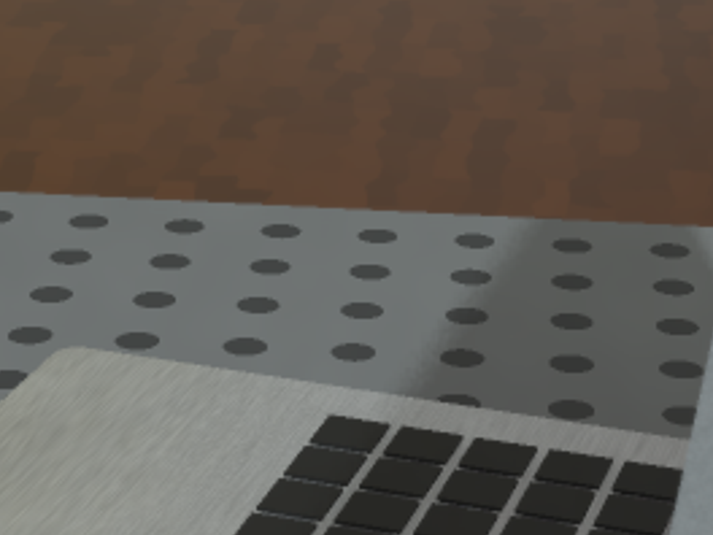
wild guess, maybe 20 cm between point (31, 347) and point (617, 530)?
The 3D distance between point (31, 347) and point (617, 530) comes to 19.7 cm.
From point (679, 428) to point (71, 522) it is 17.2 cm.
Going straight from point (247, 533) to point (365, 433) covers 6 cm.
